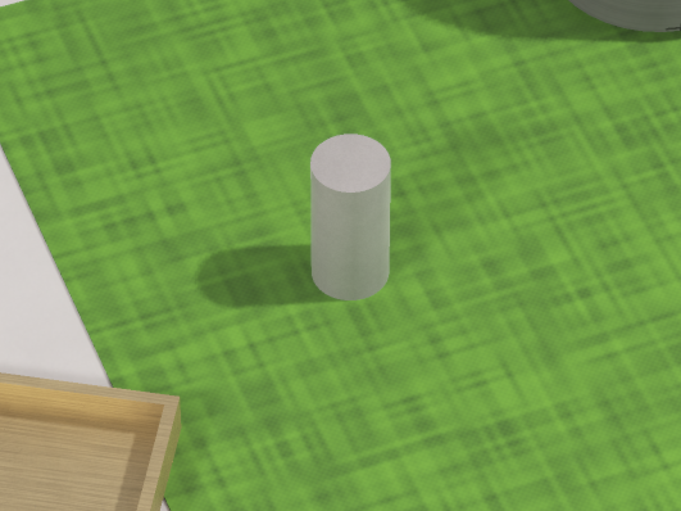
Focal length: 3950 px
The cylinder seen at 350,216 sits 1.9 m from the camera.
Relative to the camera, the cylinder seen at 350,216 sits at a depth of 1.9 m.
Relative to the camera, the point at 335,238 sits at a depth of 1.9 m.
